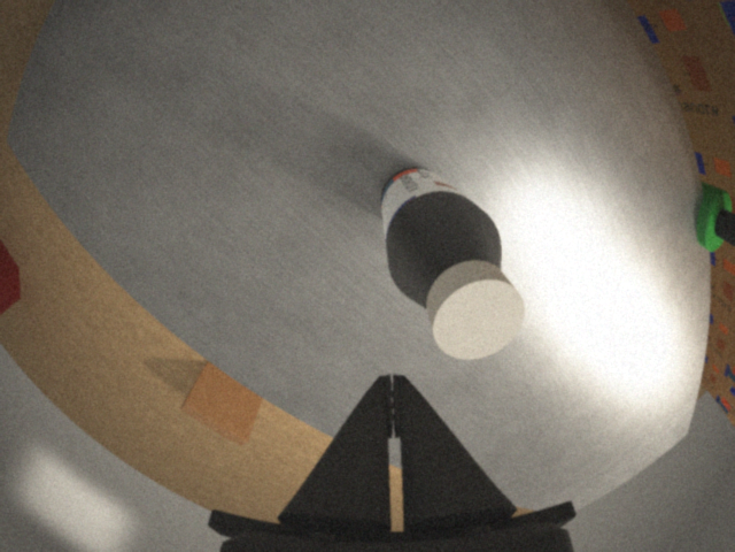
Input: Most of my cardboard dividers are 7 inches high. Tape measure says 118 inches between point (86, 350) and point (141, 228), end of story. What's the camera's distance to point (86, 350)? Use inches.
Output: That's 76 inches.
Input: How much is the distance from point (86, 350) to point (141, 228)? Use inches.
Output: 118 inches
